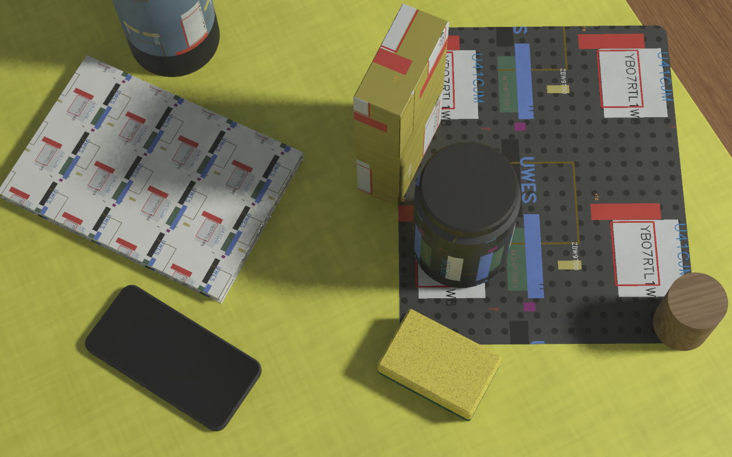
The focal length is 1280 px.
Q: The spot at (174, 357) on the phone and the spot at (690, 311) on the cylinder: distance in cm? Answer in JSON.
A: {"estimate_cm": 44}
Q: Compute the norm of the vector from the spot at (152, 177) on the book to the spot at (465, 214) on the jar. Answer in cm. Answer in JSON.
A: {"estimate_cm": 31}
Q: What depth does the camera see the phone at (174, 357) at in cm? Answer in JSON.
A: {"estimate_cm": 111}
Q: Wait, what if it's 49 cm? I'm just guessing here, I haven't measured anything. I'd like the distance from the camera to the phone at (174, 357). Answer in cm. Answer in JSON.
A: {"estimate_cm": 111}
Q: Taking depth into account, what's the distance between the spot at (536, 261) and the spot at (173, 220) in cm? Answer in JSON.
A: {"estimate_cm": 33}
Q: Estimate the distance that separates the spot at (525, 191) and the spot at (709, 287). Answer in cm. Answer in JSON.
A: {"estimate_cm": 19}
